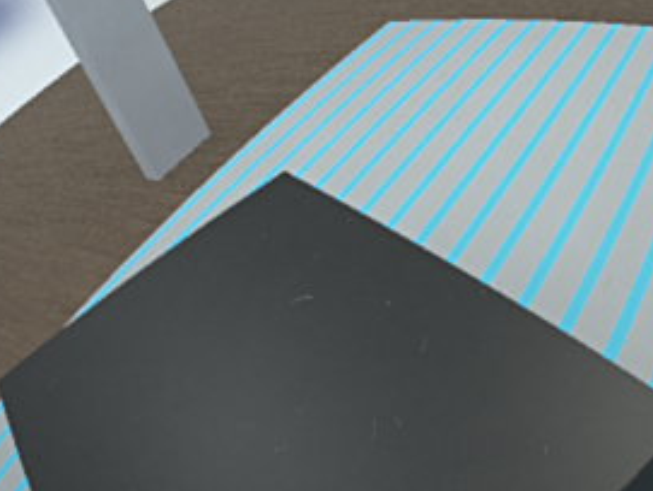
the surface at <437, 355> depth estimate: 7.6 inches
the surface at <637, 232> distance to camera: 11.8 inches
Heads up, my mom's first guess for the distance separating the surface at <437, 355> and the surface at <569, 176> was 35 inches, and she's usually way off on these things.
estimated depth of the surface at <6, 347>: 81.5 inches
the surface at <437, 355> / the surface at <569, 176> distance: 7.8 inches
